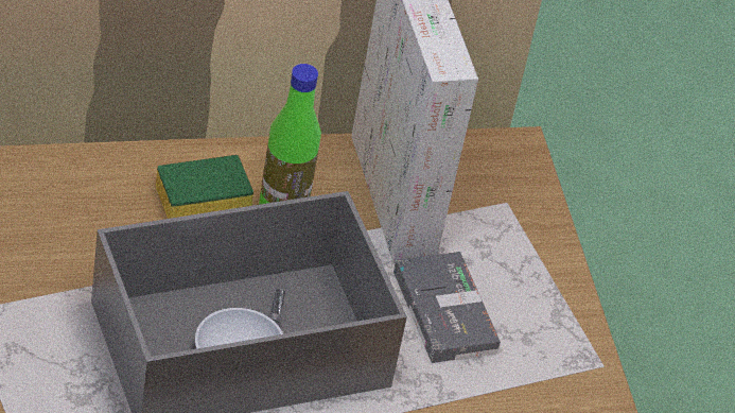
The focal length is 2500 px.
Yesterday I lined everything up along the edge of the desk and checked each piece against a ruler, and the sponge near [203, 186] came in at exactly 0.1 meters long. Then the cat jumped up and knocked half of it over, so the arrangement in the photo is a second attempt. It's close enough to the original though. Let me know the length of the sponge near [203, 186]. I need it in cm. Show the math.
True size: about 10.0 cm, as given
There's nothing to calculate: the length is 10.0 cm.
